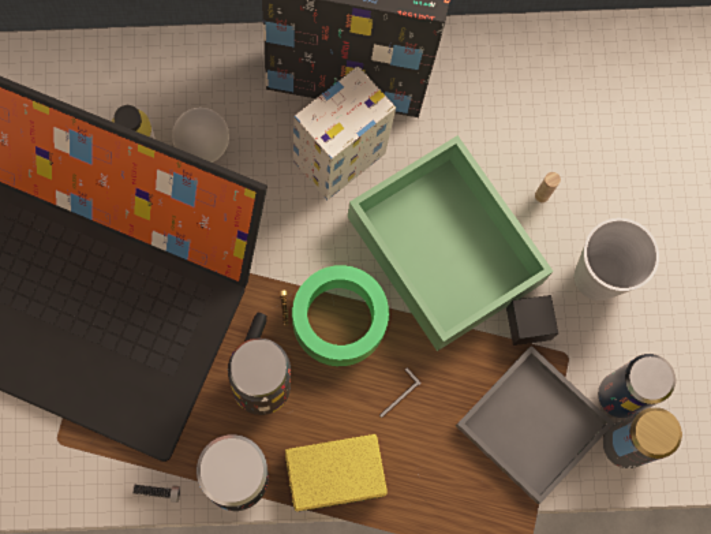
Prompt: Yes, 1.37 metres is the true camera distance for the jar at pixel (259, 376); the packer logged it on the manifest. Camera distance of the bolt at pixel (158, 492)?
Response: Roughly 1.46 metres

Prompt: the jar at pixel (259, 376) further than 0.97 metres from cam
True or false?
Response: True

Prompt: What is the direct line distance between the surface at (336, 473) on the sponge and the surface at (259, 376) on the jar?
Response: Roughly 0.16 metres

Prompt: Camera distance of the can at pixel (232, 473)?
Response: Roughly 1.38 metres

